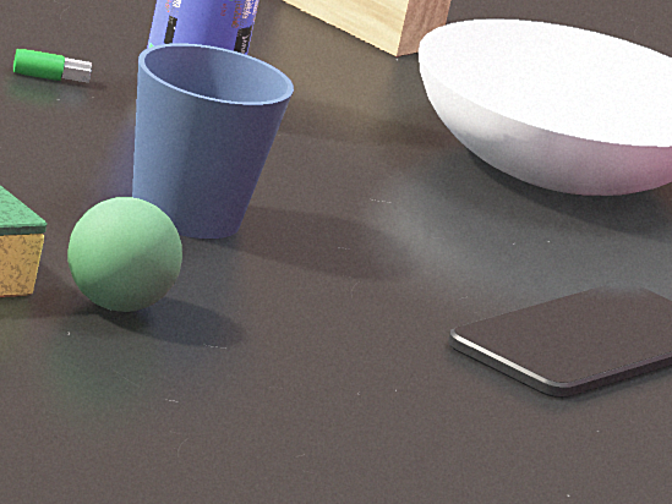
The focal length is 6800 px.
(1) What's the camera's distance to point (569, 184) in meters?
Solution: 3.63 meters.
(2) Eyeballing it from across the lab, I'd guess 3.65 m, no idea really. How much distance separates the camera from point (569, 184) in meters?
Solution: 3.63 meters.
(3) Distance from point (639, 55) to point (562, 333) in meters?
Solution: 0.35 meters.
